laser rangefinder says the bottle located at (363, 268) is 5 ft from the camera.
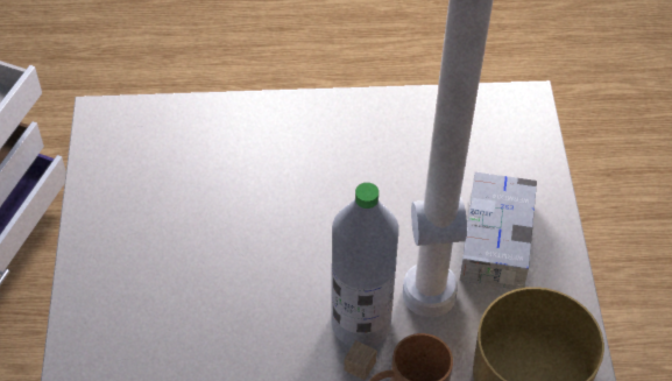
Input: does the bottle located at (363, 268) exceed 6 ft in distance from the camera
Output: no
